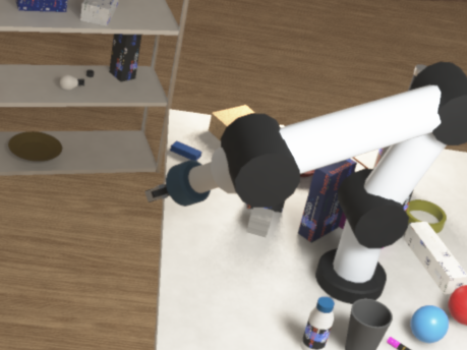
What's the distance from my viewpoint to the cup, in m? 1.83 meters.
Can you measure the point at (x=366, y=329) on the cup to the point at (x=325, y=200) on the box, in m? 0.34 meters.
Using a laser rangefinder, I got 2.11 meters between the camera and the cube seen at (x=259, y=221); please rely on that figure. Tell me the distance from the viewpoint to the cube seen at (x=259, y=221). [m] 2.11 meters.
